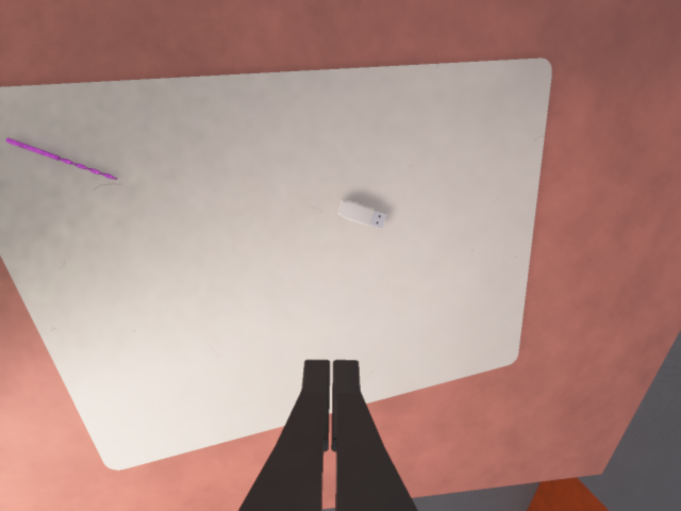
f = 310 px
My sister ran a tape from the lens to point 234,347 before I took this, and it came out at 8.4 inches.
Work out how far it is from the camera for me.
8.4 inches
